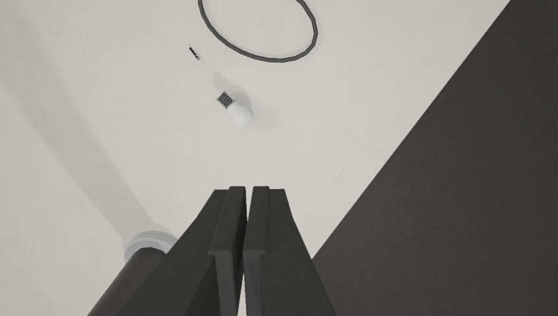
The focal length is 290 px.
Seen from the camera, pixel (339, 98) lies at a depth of 346 mm.
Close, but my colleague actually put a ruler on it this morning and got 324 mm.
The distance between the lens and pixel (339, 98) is 324 mm.
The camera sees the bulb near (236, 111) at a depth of 312 mm.
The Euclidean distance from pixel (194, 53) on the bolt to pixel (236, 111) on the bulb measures 77 mm.
